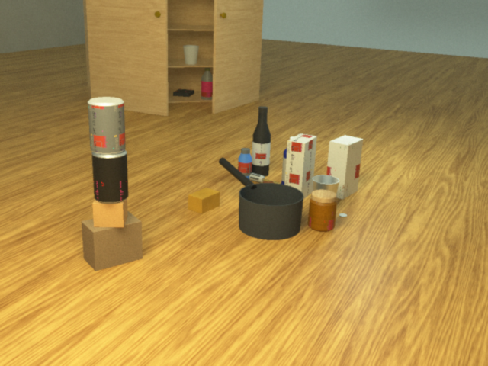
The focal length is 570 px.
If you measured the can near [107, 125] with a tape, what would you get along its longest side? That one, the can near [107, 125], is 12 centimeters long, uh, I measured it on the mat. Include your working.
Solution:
Physical size = 12.0 cm, as given
No estimate is needed, so the answer is 12.0 cm.
